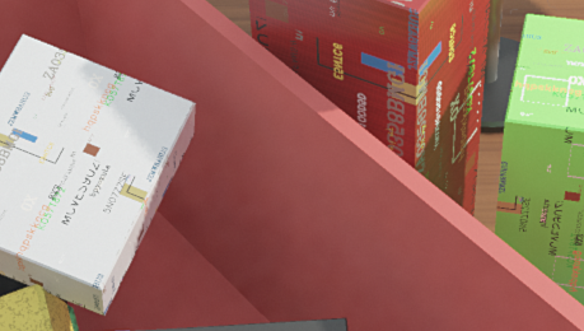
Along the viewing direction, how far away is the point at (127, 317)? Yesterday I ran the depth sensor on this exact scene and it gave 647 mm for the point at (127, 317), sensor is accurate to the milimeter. 647 mm
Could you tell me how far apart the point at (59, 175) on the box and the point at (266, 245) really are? 120 mm
